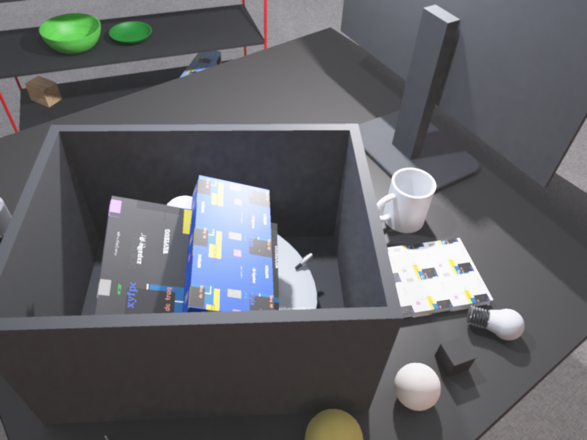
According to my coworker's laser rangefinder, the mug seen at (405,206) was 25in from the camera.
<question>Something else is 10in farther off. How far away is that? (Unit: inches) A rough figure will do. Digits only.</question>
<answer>35</answer>
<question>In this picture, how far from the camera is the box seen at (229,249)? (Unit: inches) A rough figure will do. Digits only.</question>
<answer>17</answer>
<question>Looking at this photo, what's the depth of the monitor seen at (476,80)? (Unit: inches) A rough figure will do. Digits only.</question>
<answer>24</answer>
